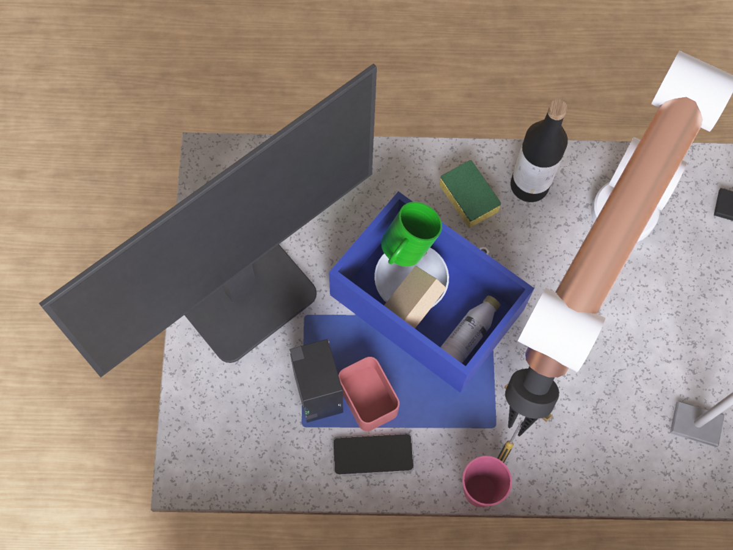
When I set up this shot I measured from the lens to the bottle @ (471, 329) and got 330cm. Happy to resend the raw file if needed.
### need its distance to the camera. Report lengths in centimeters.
330

